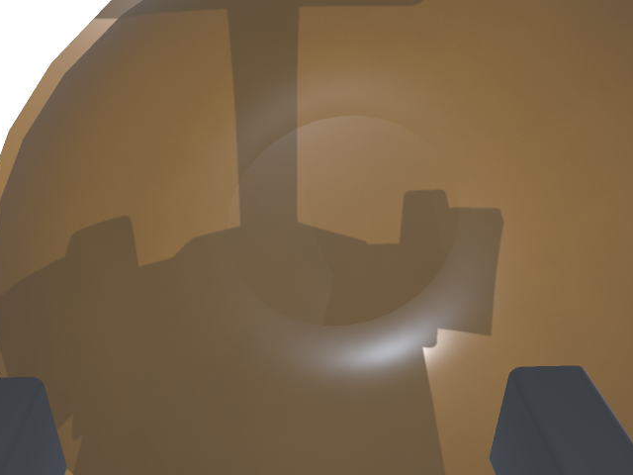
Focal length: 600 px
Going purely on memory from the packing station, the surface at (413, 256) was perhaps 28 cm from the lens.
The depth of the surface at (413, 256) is 21 cm.
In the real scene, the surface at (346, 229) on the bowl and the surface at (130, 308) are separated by 7 cm, point to point.
